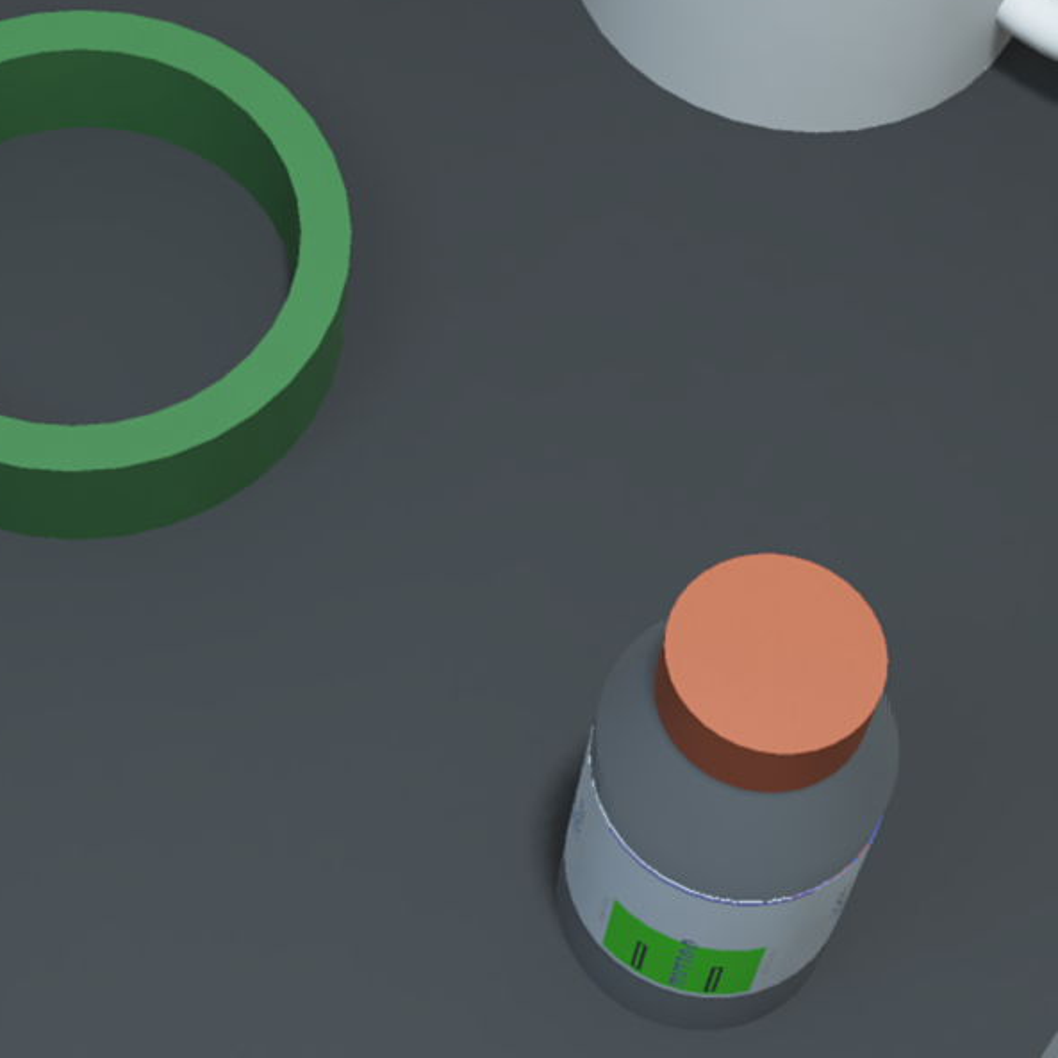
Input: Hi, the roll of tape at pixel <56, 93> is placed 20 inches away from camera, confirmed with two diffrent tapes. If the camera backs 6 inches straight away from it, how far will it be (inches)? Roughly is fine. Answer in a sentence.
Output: It works out to 26 inches.
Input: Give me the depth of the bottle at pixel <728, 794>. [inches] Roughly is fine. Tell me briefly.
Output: Depth: 15 inches.
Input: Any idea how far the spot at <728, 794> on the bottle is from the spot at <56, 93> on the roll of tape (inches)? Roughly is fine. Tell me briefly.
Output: 7 inches
